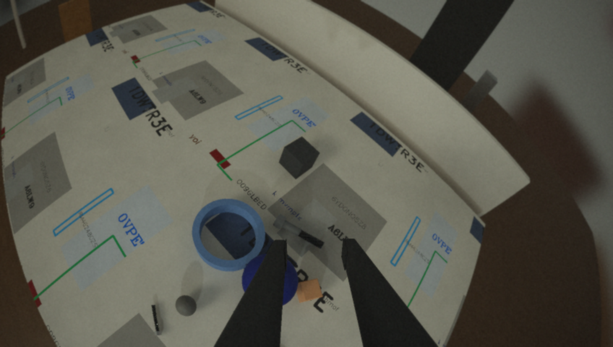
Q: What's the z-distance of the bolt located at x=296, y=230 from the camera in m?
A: 0.343
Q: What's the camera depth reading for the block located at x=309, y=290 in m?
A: 0.289
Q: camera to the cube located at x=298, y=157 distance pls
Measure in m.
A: 0.383
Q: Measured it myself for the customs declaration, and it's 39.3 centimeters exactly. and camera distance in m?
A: 0.393
